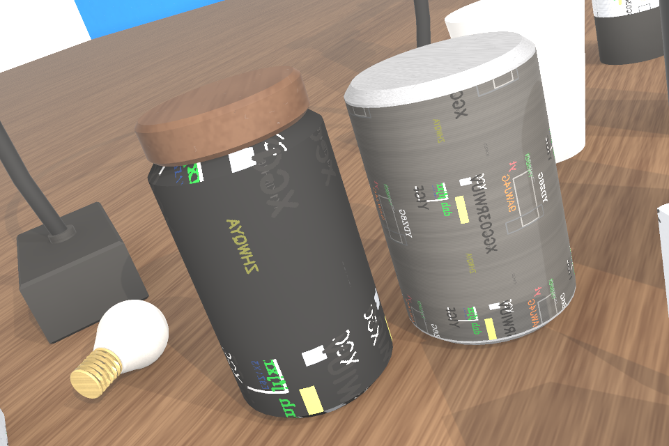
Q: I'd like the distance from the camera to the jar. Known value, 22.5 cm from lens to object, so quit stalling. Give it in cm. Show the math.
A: Depth ~ 22.5 cm (as stated)
No estimate is needed, so the answer is 22.5 cm.
